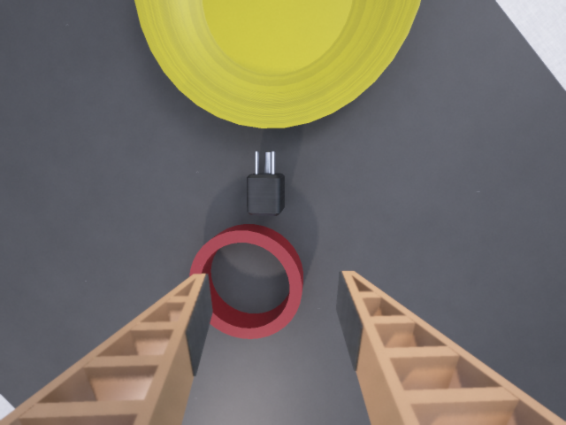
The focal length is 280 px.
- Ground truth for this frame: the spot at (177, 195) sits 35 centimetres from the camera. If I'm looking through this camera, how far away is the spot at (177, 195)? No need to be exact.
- It's 35 centimetres away.
